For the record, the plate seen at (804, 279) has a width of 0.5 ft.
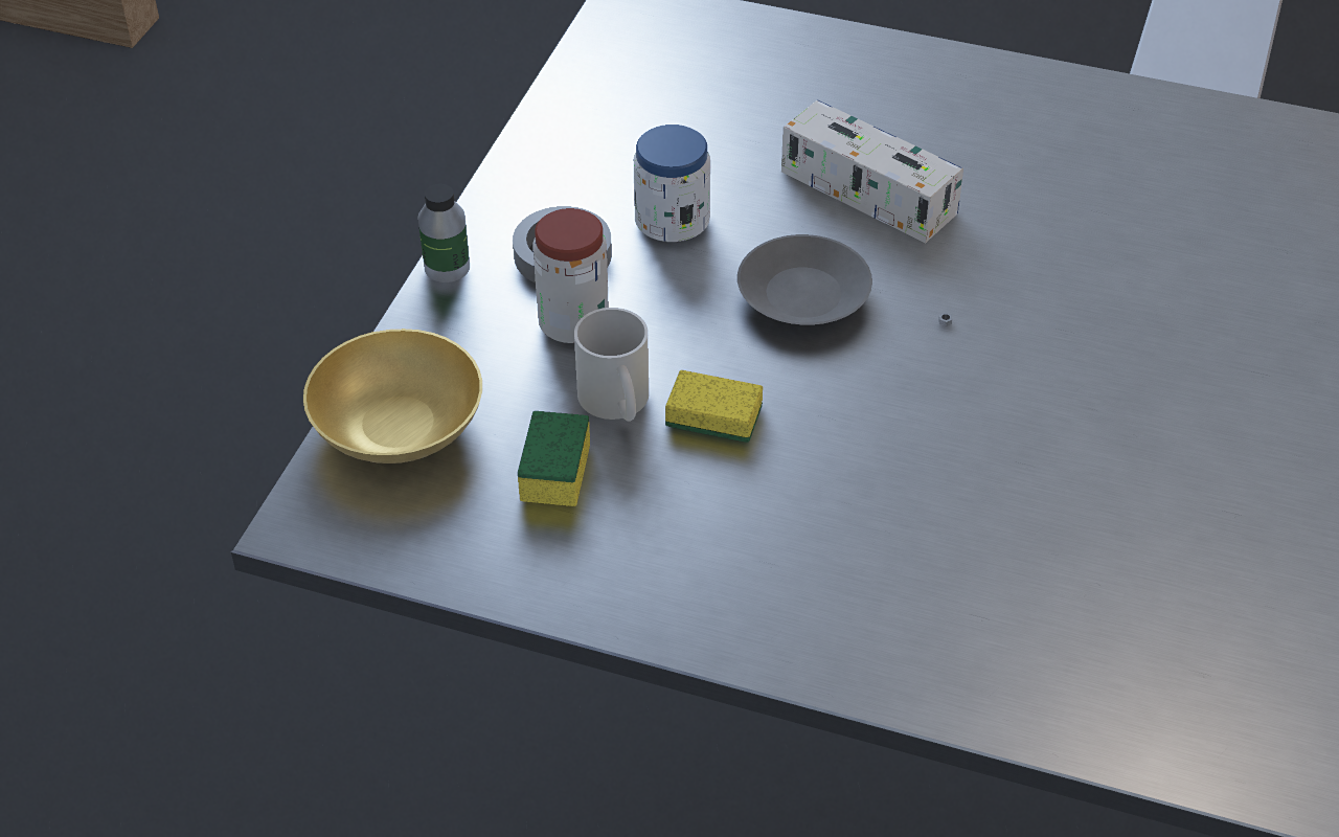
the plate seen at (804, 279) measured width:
0.5 ft
